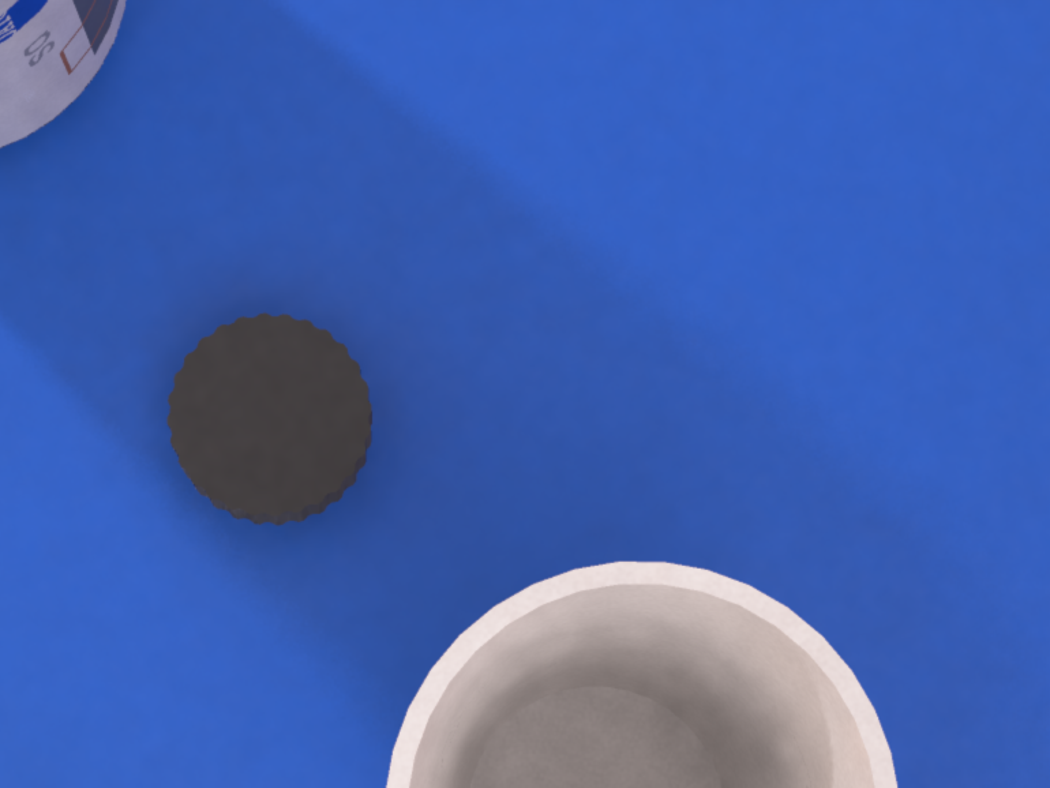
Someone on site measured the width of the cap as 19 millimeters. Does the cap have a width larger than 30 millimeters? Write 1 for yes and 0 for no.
0

